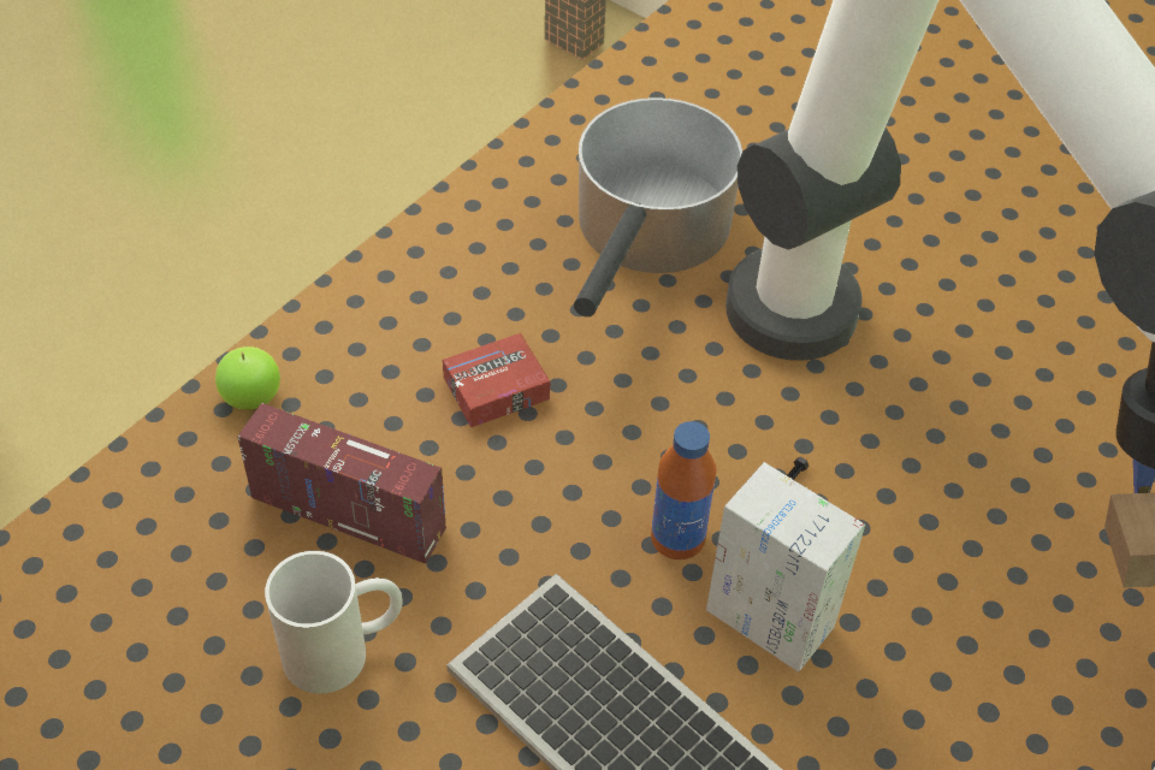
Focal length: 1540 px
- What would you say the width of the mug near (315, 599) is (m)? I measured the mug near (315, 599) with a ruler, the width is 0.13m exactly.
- The stated value is 0.13m.
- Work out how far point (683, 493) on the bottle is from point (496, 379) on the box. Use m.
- I get 0.33m.
